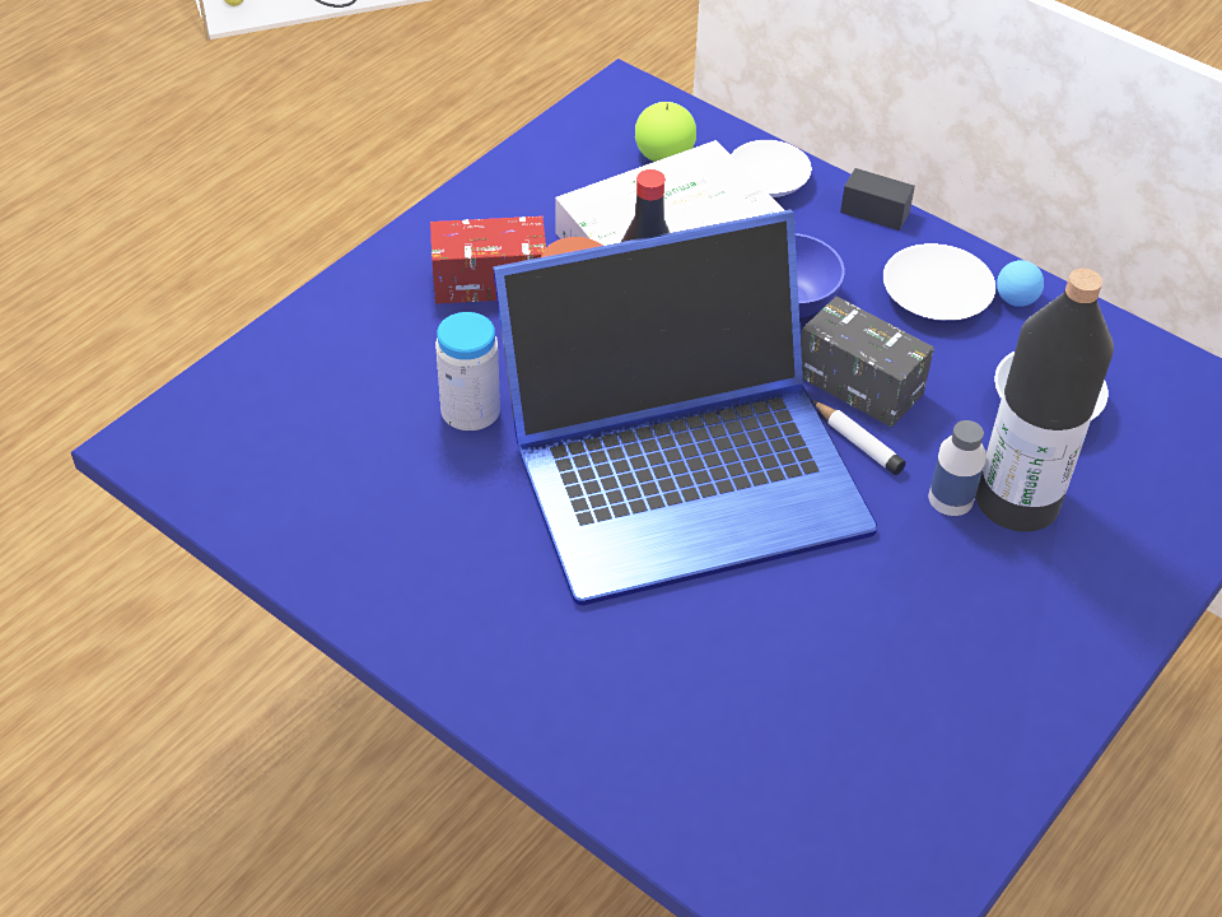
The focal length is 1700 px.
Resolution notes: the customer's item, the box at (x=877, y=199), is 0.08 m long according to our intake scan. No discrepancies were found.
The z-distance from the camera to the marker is 1.79 m.
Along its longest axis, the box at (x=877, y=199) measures 0.08 m.
